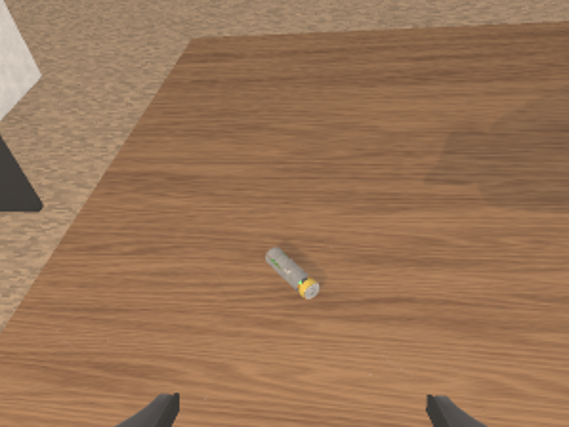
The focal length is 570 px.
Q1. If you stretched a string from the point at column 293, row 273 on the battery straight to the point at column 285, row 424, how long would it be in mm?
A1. 111 millimetres

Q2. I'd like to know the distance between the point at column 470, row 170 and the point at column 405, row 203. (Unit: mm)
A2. 67 millimetres

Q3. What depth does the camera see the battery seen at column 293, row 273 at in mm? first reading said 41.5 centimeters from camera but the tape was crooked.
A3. 405 millimetres

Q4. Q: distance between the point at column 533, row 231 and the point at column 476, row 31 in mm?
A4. 326 millimetres

